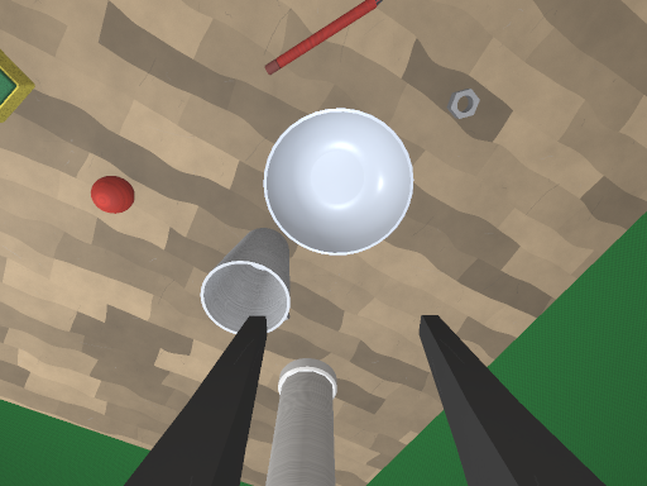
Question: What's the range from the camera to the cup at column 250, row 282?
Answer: 41.6 cm.

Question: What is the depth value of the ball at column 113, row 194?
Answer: 36.7 cm.

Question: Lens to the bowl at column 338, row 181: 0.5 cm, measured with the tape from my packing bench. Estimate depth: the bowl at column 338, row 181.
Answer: That 0.5 cm doesn't fit this picture. I'd estimate 39.3 cm.

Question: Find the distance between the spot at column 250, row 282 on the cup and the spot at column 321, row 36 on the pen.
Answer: 27.9 cm.

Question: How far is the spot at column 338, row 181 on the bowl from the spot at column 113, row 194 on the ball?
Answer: 24.7 cm.

